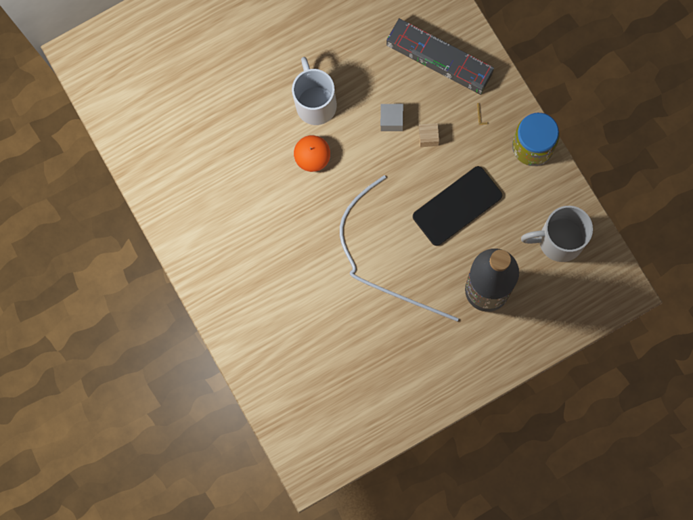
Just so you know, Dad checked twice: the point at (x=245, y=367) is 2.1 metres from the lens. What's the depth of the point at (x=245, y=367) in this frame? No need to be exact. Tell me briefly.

That's 2.1 metres.

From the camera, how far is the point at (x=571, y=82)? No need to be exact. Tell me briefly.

That's 2.9 metres.

